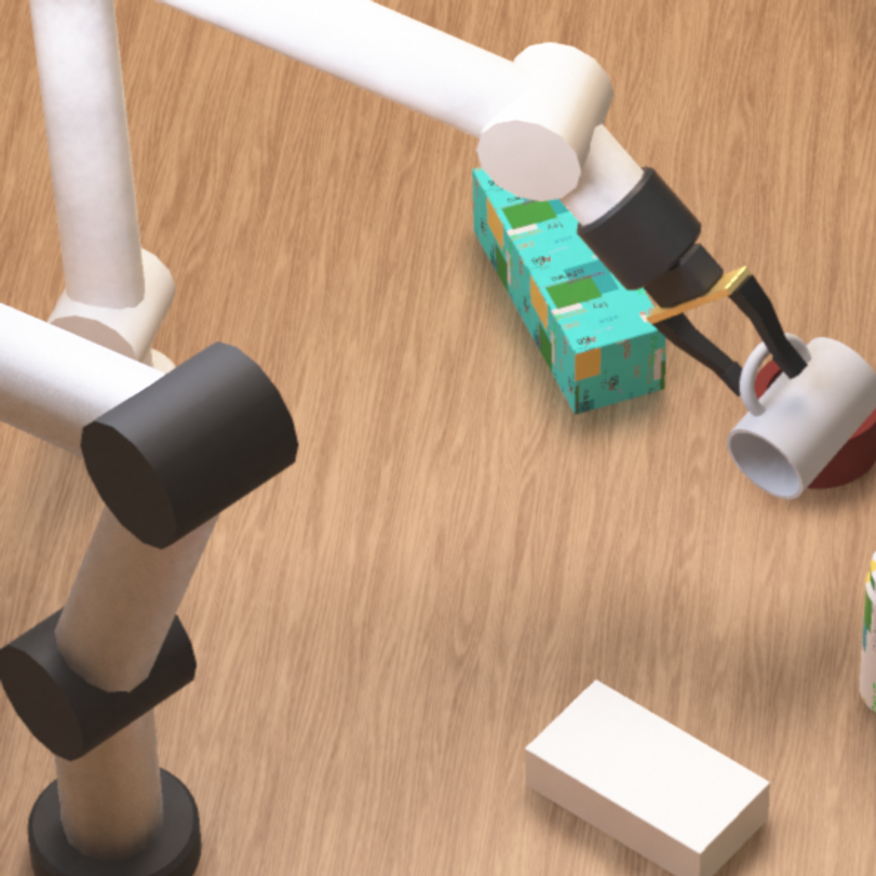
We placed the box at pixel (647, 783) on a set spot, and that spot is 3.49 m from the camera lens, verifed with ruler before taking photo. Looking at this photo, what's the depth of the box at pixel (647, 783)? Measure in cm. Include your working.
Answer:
Distance: about 349.0 cm, as given
No estimate is needed, so the answer is 349.0 cm.
